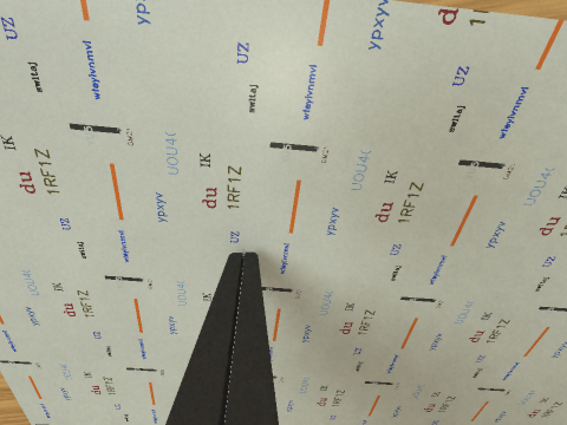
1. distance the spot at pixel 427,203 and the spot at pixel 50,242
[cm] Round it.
Roughly 12 cm in a straight line.
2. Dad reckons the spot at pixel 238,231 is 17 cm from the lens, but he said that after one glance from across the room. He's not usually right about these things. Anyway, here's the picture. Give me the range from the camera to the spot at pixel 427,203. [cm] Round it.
About 10 cm from the camera.
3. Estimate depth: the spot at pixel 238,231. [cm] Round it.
I'd say 10 cm.
